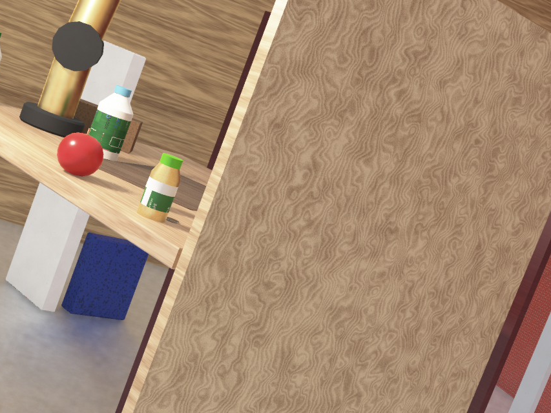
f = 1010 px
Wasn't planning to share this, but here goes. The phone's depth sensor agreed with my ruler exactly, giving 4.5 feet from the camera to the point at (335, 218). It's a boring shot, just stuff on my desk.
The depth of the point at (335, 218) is 4.5 feet.
